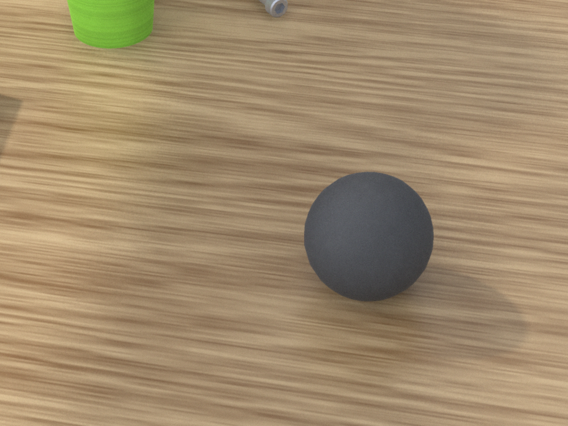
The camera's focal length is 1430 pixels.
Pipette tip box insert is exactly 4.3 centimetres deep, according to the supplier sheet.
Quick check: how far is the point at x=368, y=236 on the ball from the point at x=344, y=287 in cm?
2.8 centimetres
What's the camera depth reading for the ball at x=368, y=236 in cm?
60 centimetres
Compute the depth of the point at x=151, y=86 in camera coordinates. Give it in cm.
78 centimetres
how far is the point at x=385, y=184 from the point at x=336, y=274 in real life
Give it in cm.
4.4 centimetres
